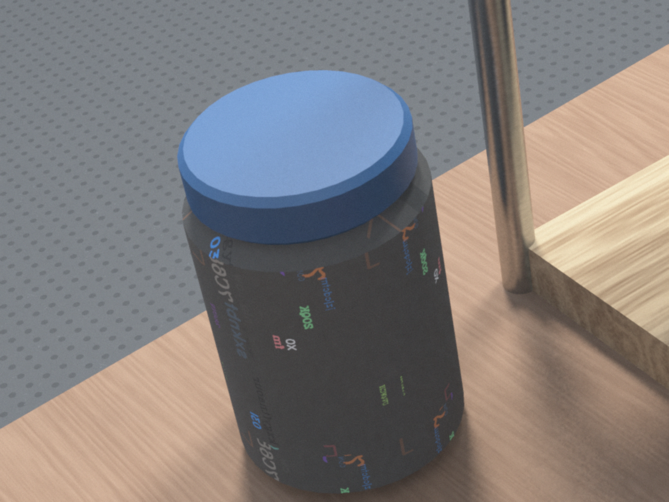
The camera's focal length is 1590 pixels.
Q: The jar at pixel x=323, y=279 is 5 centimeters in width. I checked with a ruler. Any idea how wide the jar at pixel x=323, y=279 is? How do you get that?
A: Real size ≈ 5.0 cm (given)
So the width is 5.0 cm.
